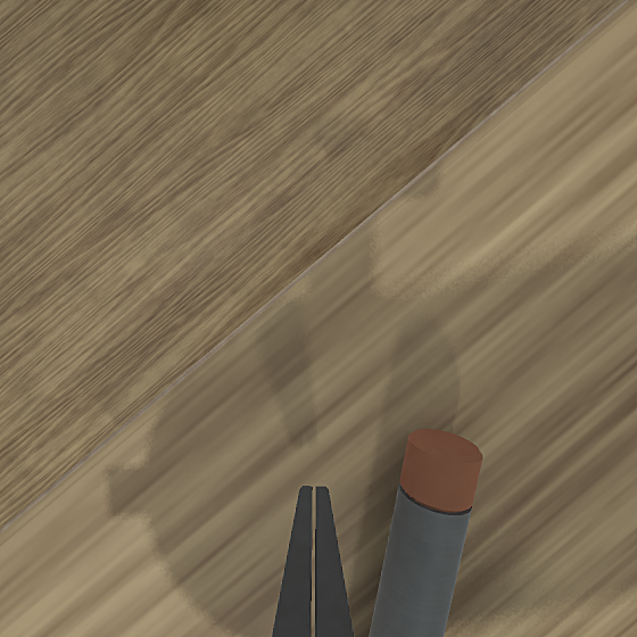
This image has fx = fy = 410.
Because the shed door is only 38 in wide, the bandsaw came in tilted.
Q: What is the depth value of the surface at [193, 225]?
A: 38 in.
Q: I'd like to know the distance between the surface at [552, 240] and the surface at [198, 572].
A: approx 5 in
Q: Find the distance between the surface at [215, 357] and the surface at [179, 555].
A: Around 2 in, point to point.
